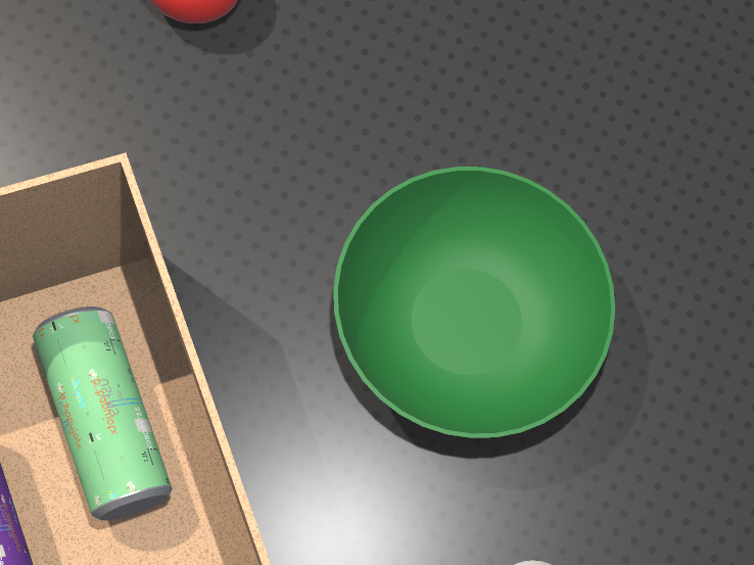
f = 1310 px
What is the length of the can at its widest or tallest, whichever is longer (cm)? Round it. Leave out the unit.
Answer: 14
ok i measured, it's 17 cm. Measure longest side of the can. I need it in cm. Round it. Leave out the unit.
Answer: 17
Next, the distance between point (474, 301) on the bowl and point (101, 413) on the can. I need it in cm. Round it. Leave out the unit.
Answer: 33
